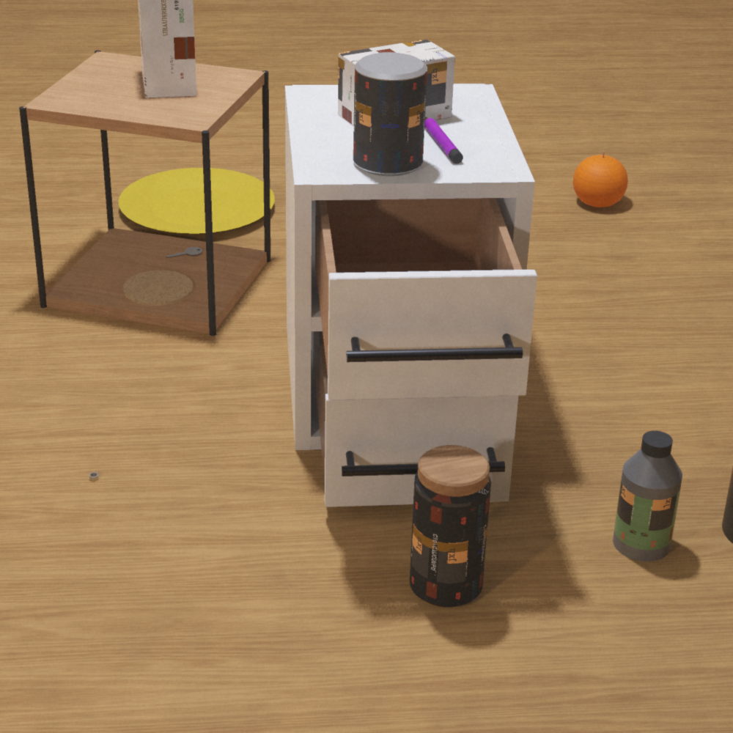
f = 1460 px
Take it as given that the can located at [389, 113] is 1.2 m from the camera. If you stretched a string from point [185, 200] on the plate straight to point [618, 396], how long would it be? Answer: Straight line: 0.64 m.
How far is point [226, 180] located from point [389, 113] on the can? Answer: I get 0.67 m.
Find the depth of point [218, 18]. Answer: The depth is 2.42 m.
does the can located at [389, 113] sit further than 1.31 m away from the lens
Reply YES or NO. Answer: NO
